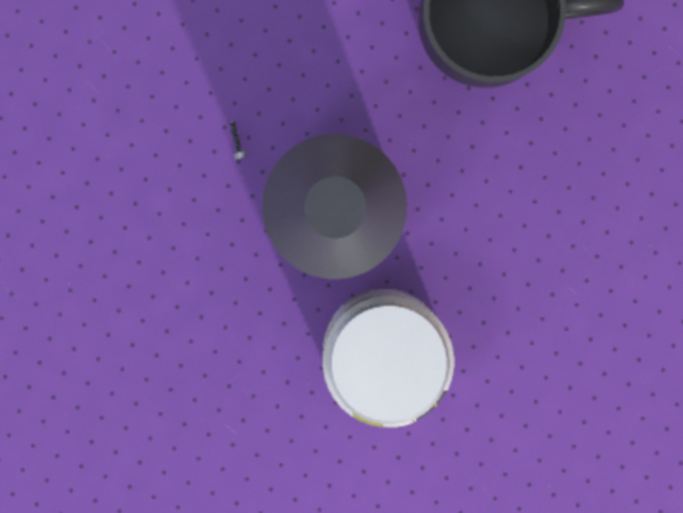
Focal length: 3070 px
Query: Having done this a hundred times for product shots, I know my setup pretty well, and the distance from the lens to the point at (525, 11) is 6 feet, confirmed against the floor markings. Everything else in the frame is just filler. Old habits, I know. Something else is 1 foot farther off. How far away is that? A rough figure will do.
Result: Going by the figure you gave, it's 7 feet.
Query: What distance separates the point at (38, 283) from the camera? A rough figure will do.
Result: That's 6 feet.
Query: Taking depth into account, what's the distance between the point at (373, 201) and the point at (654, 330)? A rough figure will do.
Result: 1 foot
